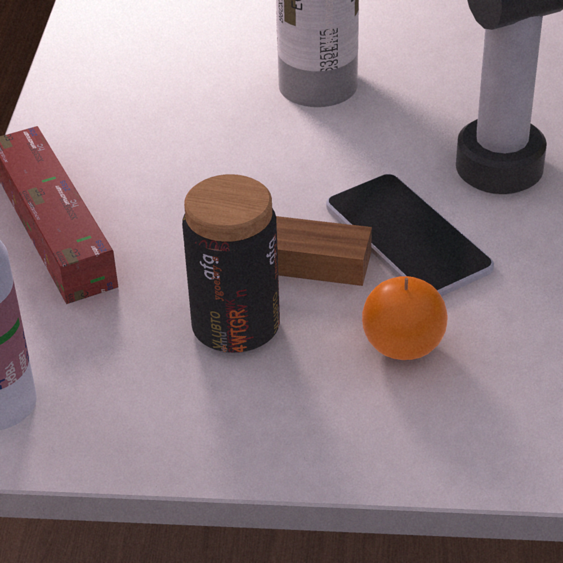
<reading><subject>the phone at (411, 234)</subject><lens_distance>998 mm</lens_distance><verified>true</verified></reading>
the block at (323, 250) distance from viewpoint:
961 mm
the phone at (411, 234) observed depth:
998 mm
